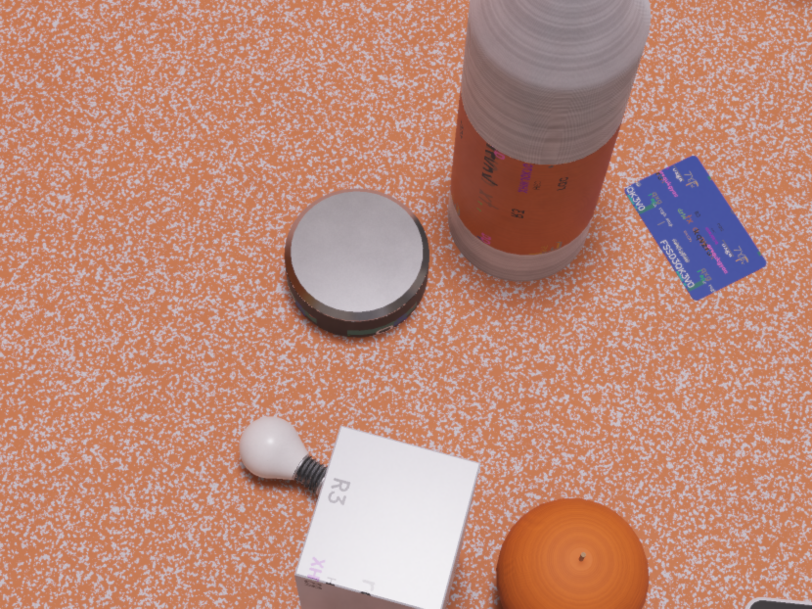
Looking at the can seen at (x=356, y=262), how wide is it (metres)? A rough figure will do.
0.08
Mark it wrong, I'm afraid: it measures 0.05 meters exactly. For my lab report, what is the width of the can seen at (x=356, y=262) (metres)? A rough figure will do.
0.05
